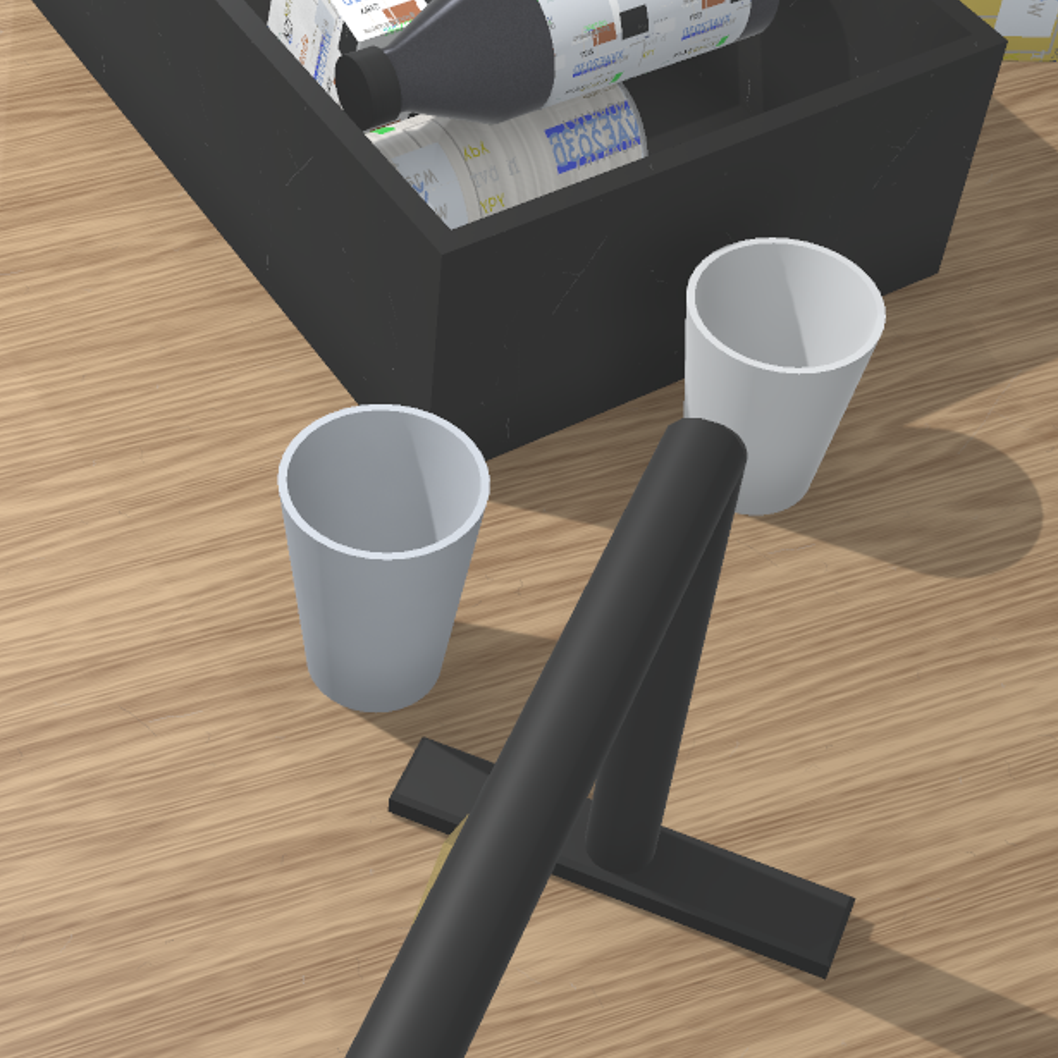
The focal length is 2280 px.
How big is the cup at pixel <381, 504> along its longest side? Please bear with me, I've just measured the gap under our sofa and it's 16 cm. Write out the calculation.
Depth: about 80.7 cm
Endpoints: (325, 694), (404, 406)
Span in the image = sqrt((404 - 325)^2 + (694 - 406)^2) = 299 px
Physical span = depth * span in the image / focal length = 80.7 * 299 / 2280 = 10.6 cm
